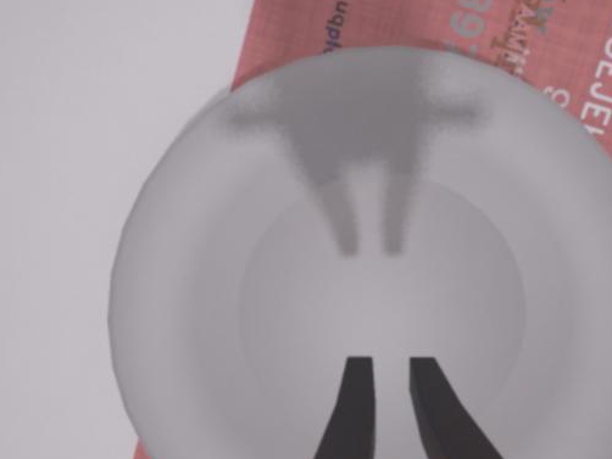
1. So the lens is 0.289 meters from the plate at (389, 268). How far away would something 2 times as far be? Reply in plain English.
That comes to 0.578 meters.
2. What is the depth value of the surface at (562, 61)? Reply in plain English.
That's 0.264 meters.
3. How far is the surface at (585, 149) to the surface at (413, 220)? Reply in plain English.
0.112 meters
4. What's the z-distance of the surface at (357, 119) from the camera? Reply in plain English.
It's 0.267 meters away.
